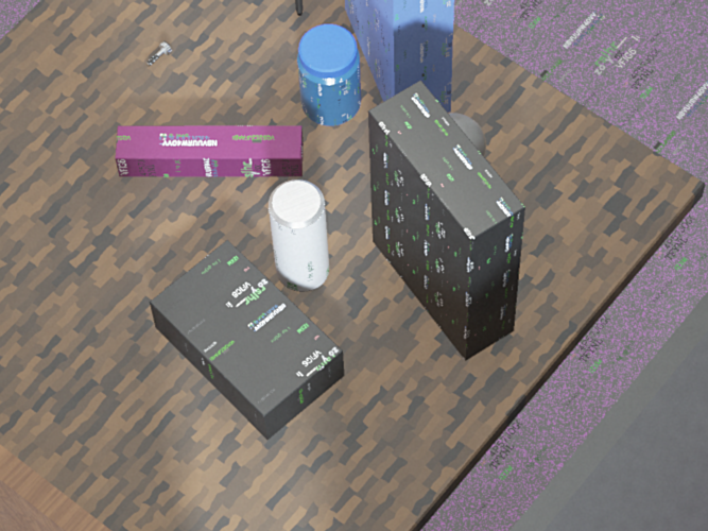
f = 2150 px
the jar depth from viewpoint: 2.13 m
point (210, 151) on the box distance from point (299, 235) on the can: 0.19 m
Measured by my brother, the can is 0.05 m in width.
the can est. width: 0.05 m
